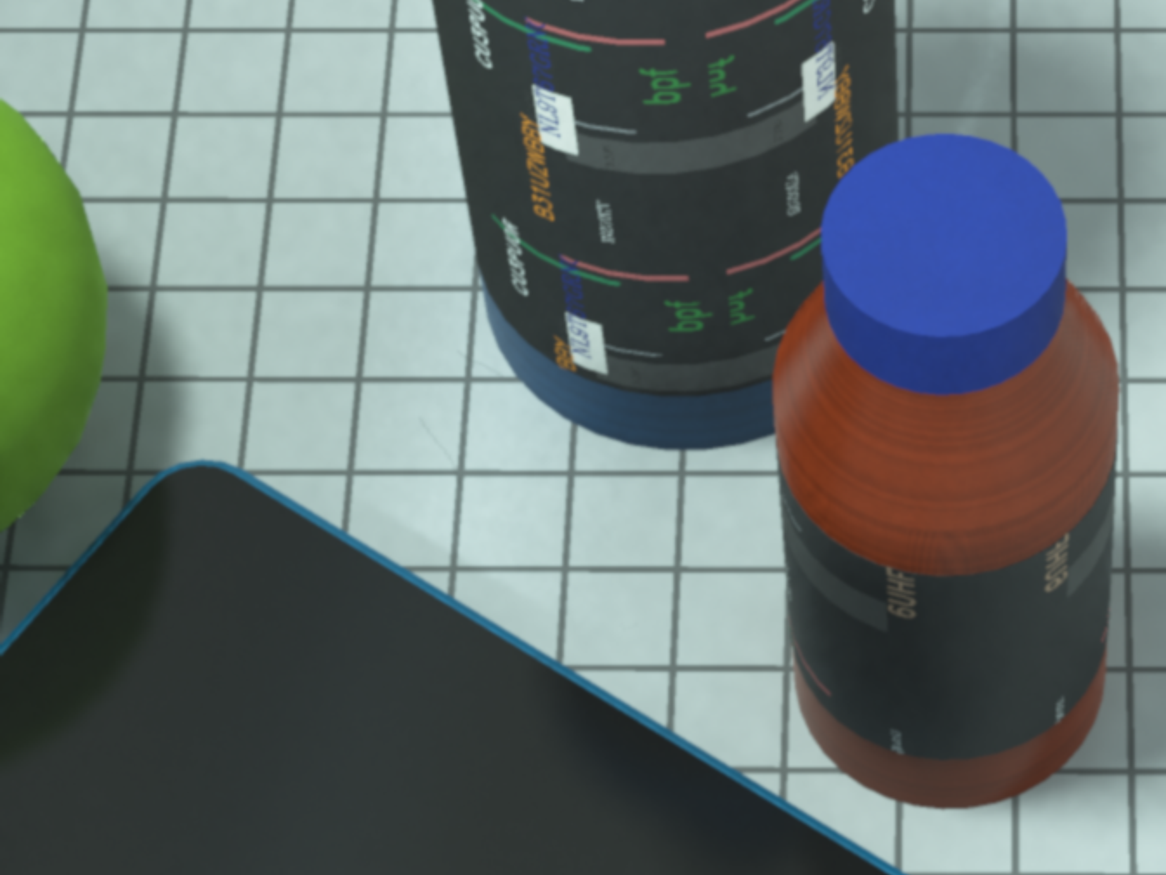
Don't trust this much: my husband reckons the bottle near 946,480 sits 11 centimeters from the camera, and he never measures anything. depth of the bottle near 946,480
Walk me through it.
Real size ≈ 4.3 cm
Edges: (778, 471), (1114, 471)
Apparent size = 1114 - 778 = 336 px
Focal length ≈ 4360 px
Depth = focal length × real size / apparent size = 4360 × 4.3 / 336 = 55.8 cm
